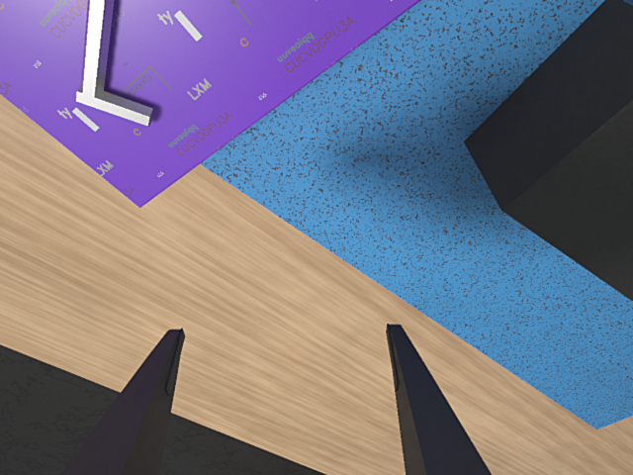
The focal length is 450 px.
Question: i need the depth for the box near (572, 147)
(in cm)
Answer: ~15.8 cm

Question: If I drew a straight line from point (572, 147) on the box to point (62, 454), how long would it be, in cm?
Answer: ~272.8 cm

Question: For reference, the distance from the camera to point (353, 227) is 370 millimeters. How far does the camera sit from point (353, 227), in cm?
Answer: 37 cm

